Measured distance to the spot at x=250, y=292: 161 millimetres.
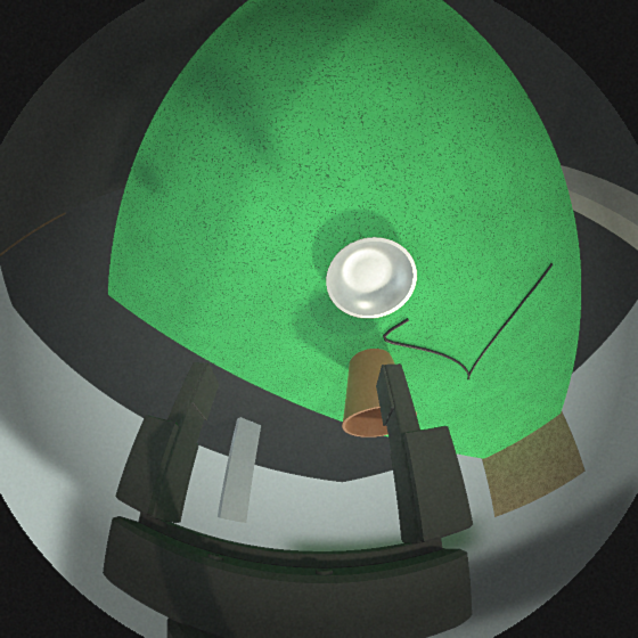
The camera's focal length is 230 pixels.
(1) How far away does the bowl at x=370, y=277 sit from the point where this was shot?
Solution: Approx. 148 millimetres.
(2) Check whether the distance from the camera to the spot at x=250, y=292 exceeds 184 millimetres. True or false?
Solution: False.
